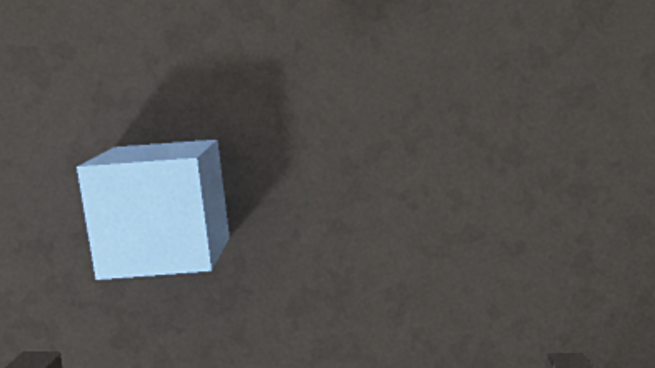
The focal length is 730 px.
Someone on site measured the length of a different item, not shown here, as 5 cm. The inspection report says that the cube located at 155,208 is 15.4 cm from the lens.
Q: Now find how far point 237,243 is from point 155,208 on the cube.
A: 3.1 cm
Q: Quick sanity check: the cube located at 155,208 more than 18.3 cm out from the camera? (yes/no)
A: no
